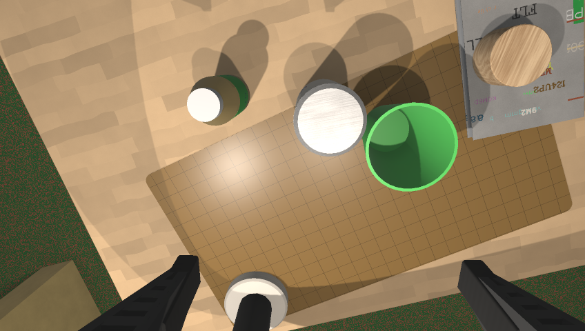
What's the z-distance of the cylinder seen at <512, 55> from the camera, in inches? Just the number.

13.6

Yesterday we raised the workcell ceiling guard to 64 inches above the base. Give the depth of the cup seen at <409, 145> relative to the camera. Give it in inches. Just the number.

16.2

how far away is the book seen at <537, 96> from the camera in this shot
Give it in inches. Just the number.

15.5

